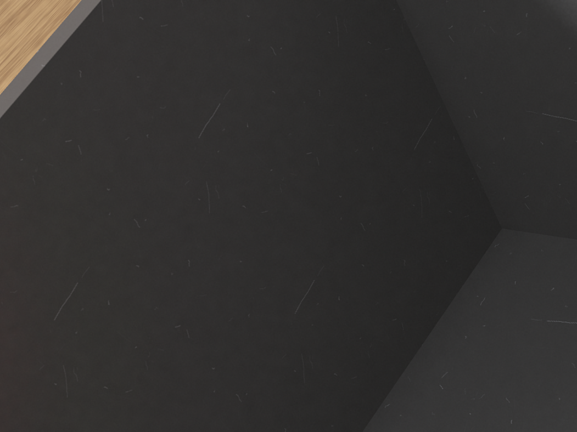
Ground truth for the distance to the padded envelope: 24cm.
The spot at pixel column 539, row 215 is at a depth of 96cm.
